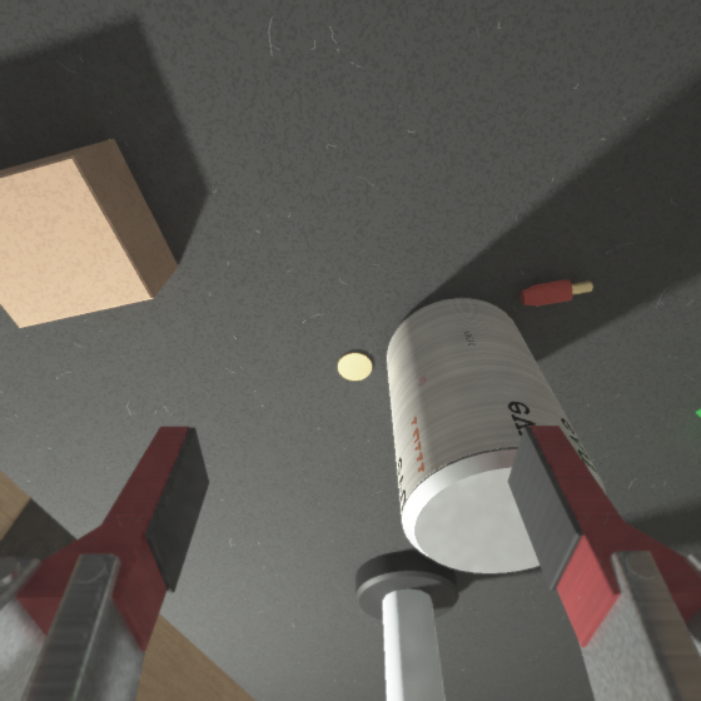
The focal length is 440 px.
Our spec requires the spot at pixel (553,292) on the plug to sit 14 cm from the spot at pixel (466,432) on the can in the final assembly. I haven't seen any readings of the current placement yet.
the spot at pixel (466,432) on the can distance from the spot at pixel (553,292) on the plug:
10.4 cm
